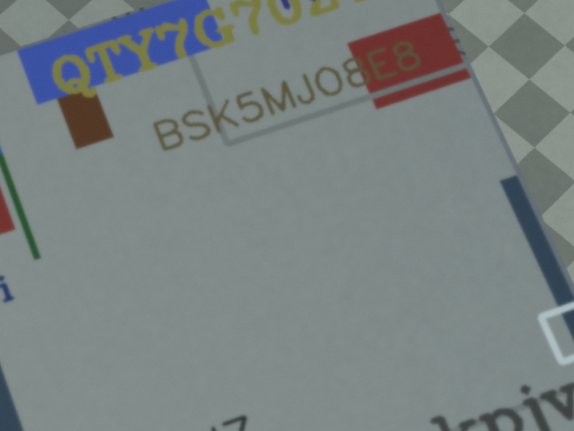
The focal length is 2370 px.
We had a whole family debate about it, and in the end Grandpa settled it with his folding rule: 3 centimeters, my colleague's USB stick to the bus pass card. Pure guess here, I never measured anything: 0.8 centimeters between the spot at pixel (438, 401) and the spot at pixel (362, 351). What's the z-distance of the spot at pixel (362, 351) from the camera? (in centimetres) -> 23.8
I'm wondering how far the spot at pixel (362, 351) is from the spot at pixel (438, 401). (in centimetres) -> 0.9
